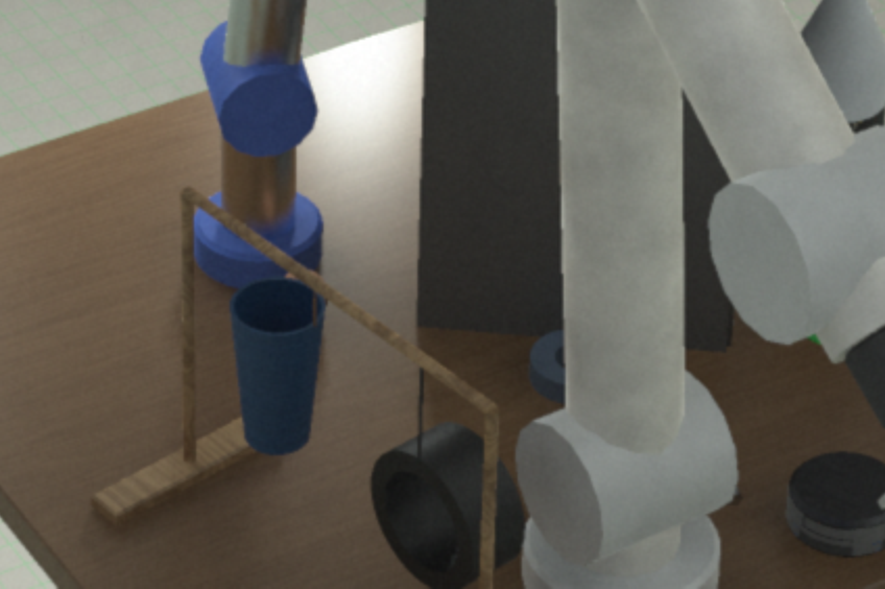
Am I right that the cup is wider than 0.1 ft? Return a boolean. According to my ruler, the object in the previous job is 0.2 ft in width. true
